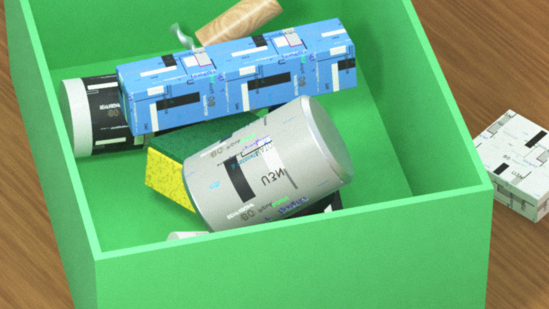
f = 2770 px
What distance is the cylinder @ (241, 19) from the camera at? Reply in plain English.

The distance from the camera to the cylinder @ (241, 19) is 2.25 m.

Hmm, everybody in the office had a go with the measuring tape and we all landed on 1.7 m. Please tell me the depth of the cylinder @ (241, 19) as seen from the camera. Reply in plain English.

The cylinder @ (241, 19) is at a depth of 1.7 m.

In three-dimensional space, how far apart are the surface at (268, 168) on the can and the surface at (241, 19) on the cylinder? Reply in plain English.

The 3D distance between the surface at (268, 168) on the can and the surface at (241, 19) on the cylinder comes to 0.2 m.

